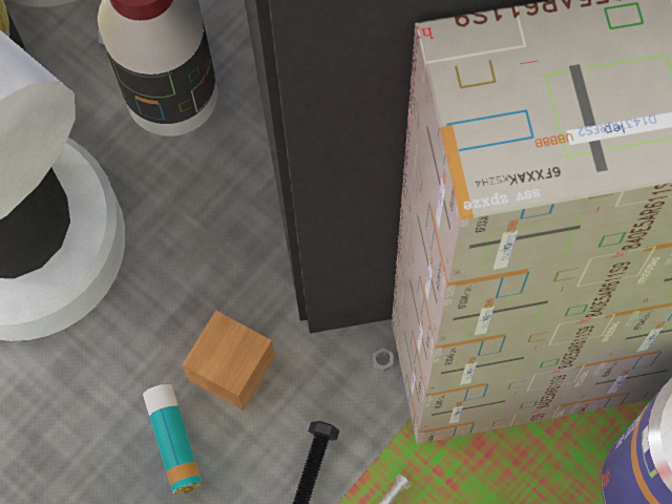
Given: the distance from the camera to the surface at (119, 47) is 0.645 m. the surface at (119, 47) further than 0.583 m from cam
yep
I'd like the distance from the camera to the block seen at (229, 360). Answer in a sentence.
The block seen at (229, 360) has a depth from the camera of 0.654 m.
